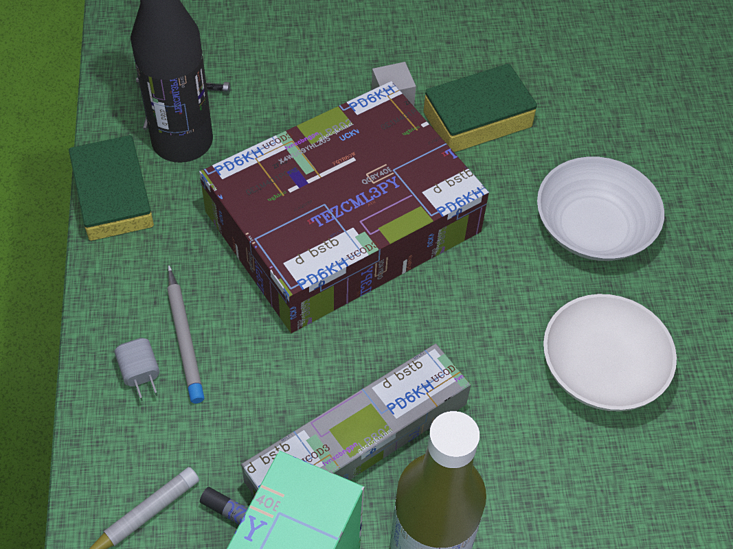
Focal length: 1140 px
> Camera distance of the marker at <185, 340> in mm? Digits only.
969
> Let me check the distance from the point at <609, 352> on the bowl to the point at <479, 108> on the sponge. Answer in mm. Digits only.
271
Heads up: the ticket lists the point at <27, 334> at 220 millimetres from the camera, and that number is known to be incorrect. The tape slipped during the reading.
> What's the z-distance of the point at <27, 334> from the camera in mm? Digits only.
1922
